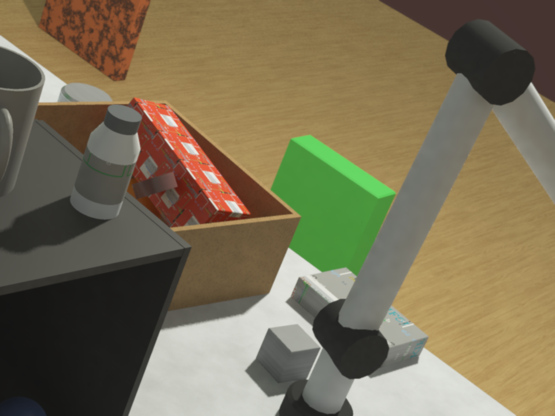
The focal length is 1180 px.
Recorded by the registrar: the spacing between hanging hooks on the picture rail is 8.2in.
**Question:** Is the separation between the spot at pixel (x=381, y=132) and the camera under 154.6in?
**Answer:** no

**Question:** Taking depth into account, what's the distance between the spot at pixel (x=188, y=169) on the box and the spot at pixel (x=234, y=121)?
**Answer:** around 112.8in

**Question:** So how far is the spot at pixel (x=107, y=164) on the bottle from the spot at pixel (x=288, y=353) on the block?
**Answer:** around 17.2in

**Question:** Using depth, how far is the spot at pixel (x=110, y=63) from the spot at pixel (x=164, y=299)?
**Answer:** around 129in

